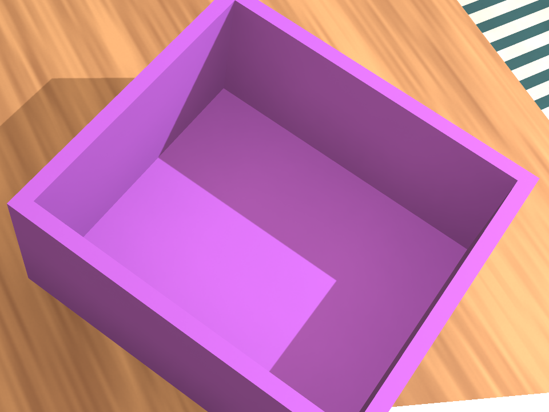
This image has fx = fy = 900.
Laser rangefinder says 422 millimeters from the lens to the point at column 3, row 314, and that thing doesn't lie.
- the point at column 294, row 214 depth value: 461 millimeters
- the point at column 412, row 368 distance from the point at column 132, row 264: 153 millimeters
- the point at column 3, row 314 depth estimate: 422 millimeters
